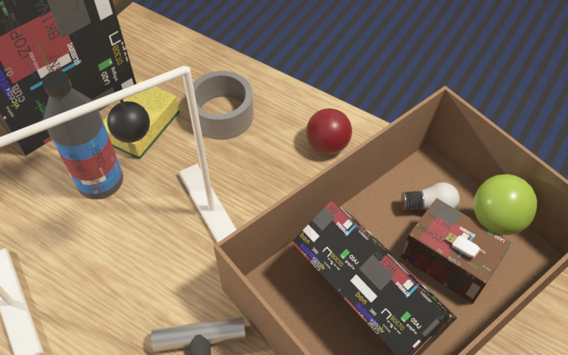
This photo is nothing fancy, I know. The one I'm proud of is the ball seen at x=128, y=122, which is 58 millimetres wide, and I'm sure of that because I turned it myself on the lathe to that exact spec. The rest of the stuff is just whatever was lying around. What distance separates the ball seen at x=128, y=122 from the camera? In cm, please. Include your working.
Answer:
Physical size ≈ 5.8 cm (from the question)
Edges: (107, 122), (149, 122)
Size in pixels = 149 - 107 = 42 px
Focal length ≈ 610 px
Distance = focal length × physical size / size in pixels = 610 × 5.8 / 42 = 84.2 cm
